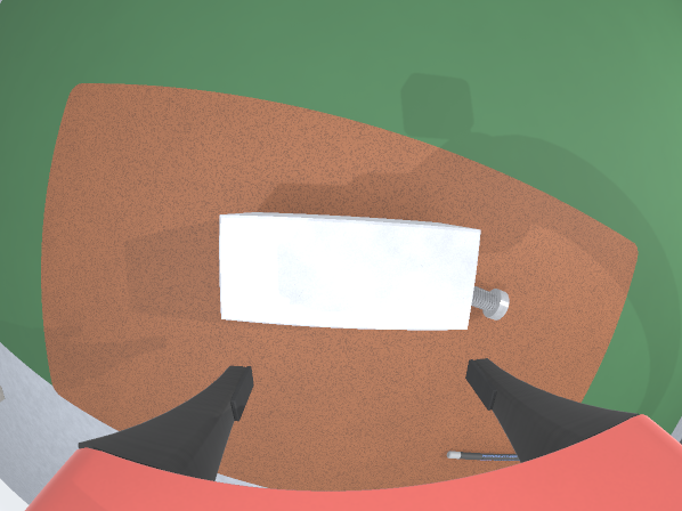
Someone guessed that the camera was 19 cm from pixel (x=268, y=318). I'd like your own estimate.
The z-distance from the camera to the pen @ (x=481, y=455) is 26.5 cm.
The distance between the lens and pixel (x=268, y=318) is 15.9 cm.
